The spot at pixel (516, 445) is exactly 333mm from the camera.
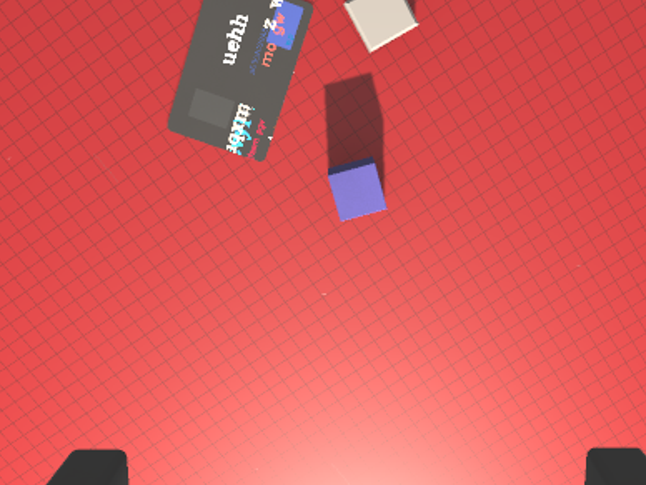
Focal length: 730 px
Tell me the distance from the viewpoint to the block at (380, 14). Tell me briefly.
That's 271mm.
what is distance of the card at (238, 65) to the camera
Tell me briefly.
294mm from the camera.
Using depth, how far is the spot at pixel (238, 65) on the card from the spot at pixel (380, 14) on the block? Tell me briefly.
Straight line: 61mm.
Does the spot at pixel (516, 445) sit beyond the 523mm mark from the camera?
No
